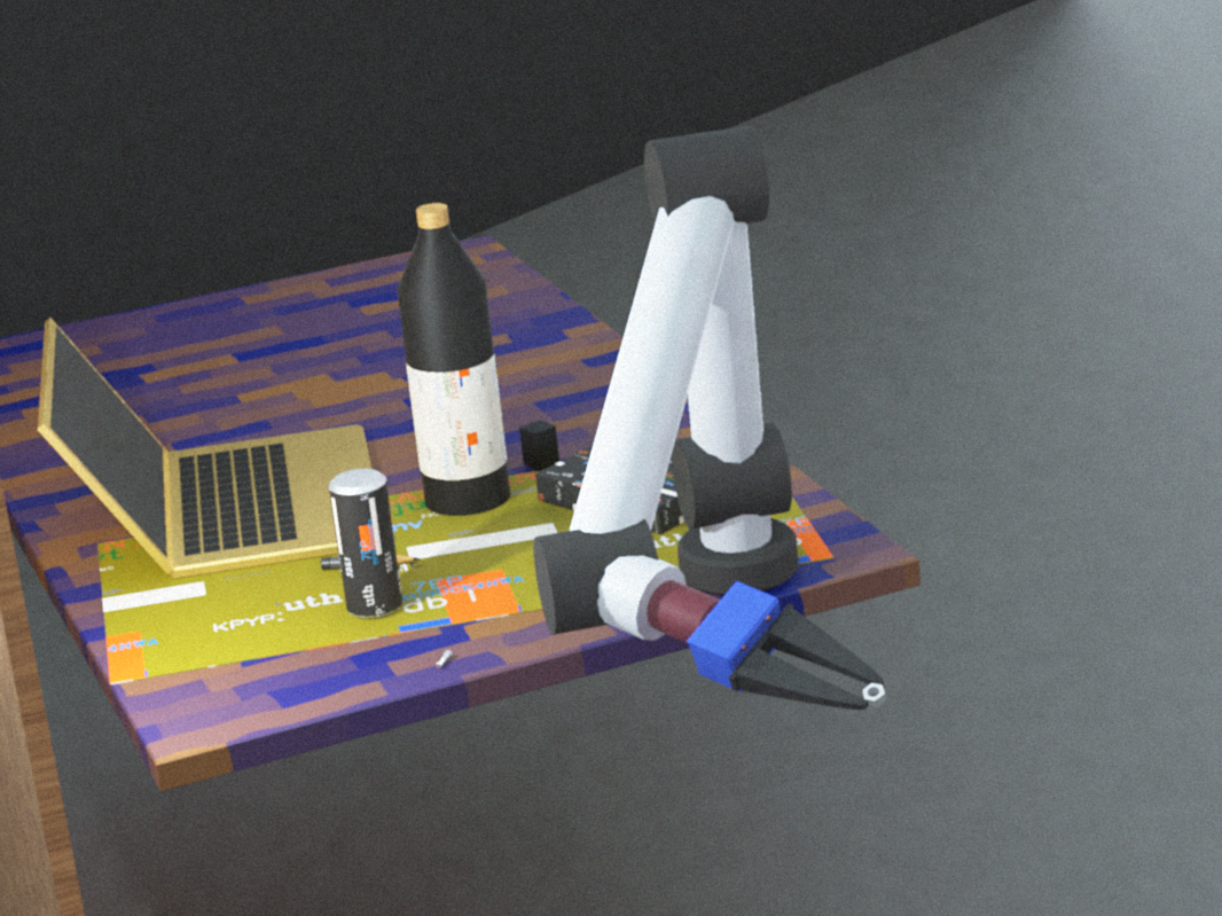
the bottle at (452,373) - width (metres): 0.09
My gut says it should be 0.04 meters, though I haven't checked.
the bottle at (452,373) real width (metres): 0.09
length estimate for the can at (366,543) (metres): 0.14
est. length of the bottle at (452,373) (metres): 0.32
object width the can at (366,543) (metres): 0.05
